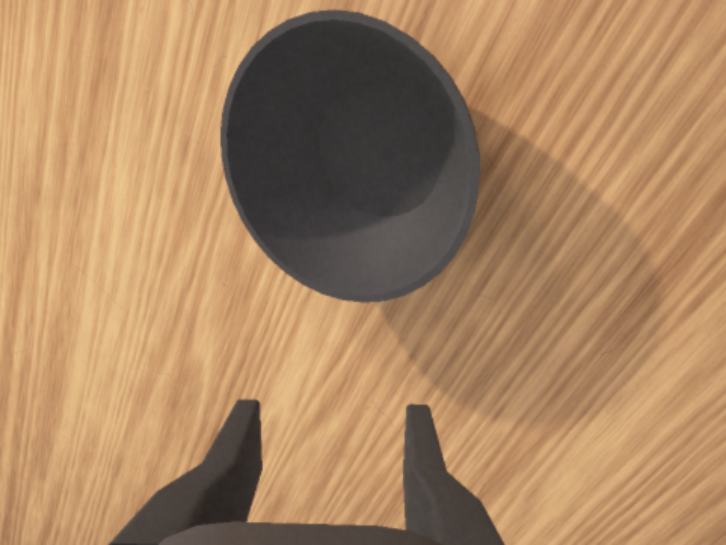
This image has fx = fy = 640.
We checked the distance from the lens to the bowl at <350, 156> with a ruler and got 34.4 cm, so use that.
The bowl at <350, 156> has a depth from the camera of 34.4 cm.
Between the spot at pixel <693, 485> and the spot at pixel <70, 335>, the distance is 45.8 cm.
